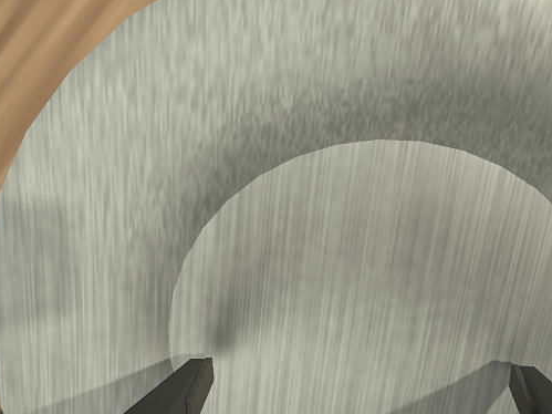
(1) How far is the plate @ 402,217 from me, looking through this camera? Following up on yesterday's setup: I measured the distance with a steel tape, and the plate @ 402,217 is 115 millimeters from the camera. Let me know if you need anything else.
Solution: 115 millimeters
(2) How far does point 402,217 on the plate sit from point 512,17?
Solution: 46 millimeters
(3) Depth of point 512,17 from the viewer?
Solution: 93 millimeters
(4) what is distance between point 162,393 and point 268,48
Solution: 72 millimeters
